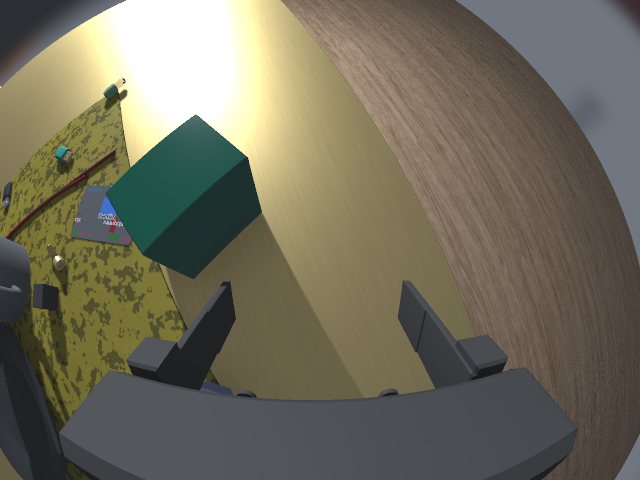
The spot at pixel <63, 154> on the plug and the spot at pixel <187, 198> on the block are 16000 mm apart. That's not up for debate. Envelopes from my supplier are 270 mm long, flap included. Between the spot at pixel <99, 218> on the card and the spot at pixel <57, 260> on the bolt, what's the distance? 61 mm
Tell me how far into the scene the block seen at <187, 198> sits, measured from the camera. 115 mm
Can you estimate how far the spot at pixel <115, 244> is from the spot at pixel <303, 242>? 163 mm
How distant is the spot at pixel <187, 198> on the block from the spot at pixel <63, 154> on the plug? It looks closer to 253 mm, so I'd double-check that 16000 mm.
